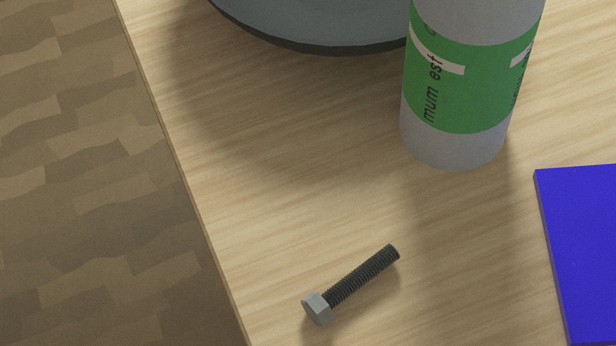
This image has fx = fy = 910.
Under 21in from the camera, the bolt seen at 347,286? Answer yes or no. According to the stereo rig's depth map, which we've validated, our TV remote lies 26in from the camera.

yes

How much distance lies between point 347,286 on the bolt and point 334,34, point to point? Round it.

6in

